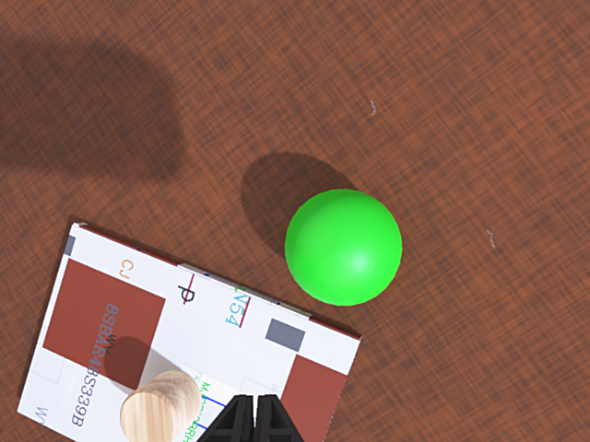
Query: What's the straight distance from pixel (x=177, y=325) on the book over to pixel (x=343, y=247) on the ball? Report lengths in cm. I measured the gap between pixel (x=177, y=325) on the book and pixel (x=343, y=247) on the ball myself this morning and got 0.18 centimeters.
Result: About 12 centimeters, going by the photo. Is 0.18 centimeters a typo?
